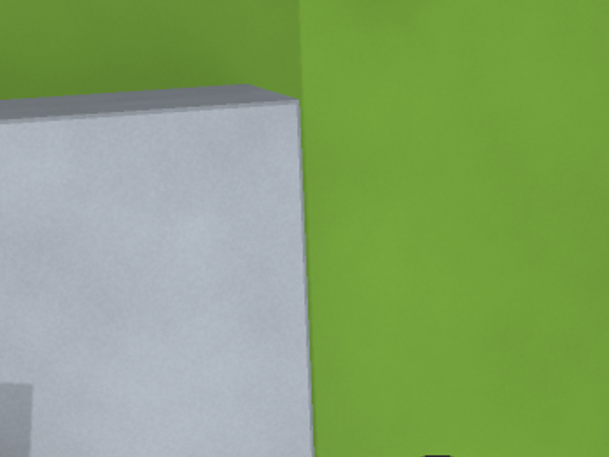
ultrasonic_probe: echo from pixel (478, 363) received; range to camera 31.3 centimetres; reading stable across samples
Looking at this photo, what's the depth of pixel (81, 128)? Roughly 20.7 centimetres.
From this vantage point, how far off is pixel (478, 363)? 31.3 centimetres.
